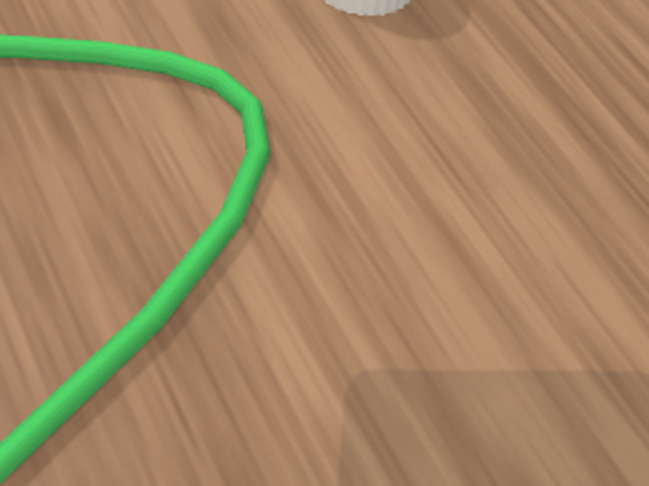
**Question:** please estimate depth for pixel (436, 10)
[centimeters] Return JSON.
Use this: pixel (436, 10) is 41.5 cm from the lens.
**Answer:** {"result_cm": 41.5}

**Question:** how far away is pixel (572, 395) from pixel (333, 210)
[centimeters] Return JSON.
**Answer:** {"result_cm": 7.9}

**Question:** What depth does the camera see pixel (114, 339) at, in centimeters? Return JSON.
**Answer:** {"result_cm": 30.1}

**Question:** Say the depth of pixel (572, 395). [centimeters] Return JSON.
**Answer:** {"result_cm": 31.6}

